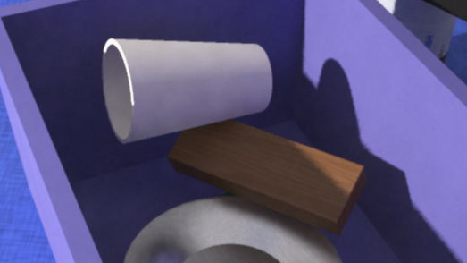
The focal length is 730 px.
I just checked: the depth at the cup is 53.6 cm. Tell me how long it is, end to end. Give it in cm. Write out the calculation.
Depth ≈ 53.6 cm (given)
Endpoints: (104, 91), (271, 91)
Size in pixels = 271 - 104 = 167 px
Real size = depth * size in pixels / focal length = 53.6 * 167 / 730 = 12.3 cm
